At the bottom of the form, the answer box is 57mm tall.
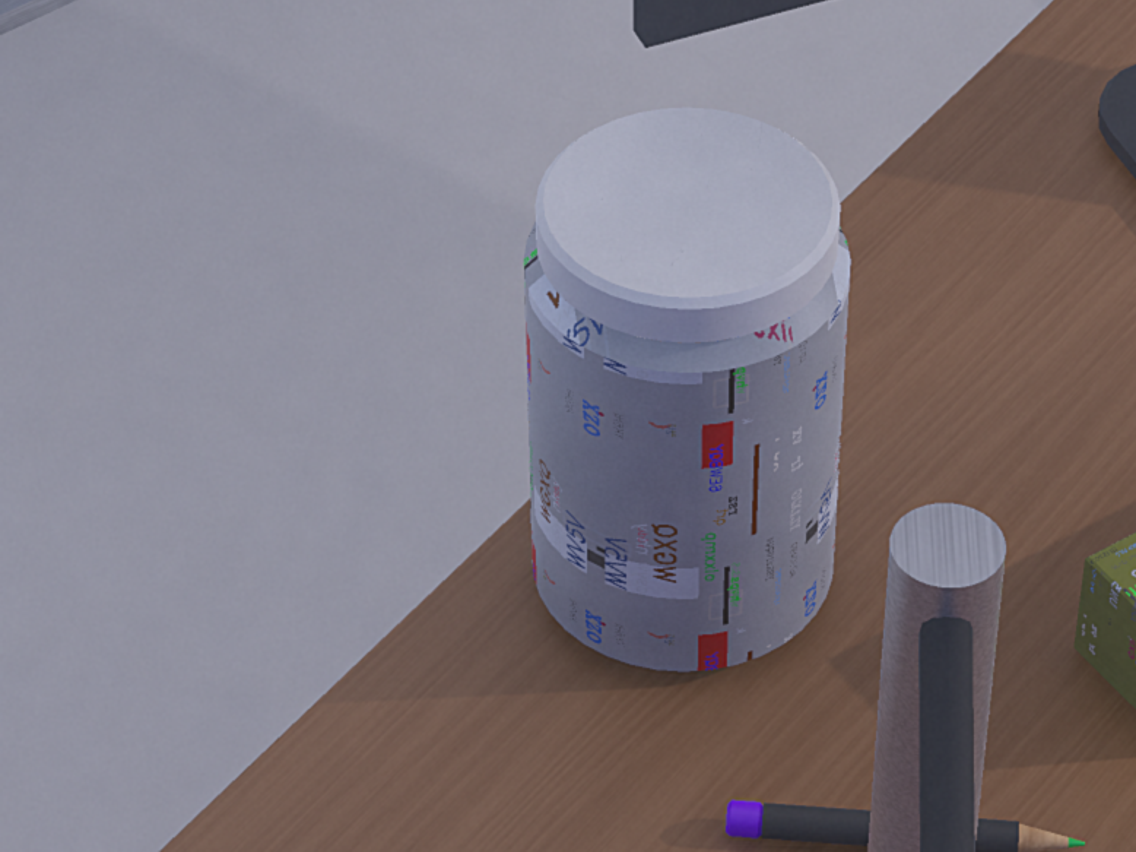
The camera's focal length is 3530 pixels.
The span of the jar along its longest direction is 149mm.
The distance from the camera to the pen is 894mm.
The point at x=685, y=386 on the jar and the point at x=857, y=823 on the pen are 123mm apart.
